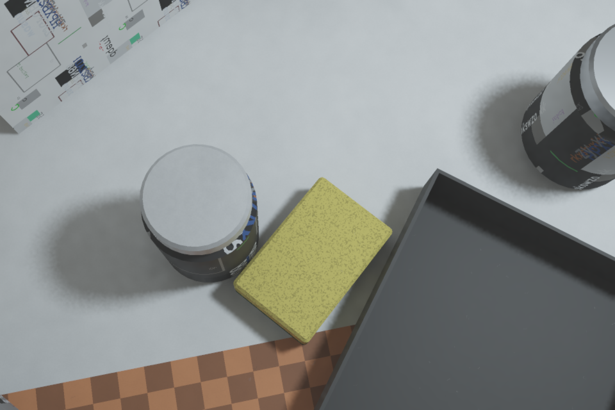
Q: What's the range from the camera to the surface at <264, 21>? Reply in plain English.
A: Around 49.5 centimeters.
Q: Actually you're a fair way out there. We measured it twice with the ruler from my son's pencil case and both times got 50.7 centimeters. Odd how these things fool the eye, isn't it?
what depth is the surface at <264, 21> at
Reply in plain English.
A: The camera is 50.7 centimeters from the surface at <264, 21>.
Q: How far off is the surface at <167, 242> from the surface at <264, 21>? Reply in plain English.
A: Straight line: 22.3 centimeters.
